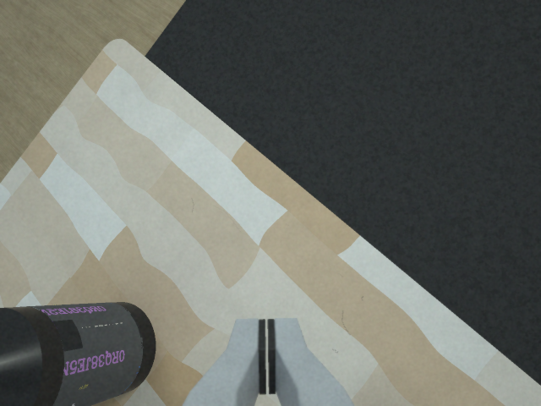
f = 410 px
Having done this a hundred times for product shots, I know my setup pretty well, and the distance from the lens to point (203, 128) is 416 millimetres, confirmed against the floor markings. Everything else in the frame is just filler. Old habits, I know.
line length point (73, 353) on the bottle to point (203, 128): 234 millimetres
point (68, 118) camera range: 483 millimetres
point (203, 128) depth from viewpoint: 416 millimetres
